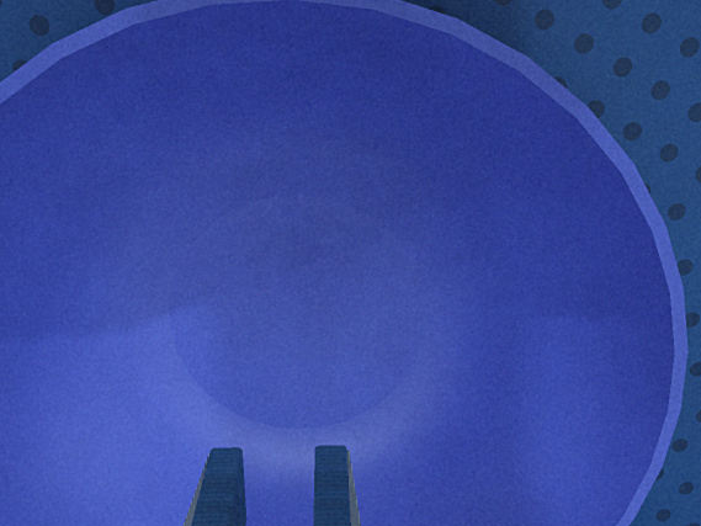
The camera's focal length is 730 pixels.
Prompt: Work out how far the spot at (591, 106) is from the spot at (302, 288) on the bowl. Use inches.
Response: 3.7

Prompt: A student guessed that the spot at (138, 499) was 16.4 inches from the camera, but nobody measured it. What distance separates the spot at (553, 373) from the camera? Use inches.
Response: 7.8

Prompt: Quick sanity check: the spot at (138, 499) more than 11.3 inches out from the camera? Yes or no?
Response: No.

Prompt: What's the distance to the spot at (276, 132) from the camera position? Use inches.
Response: 7.3

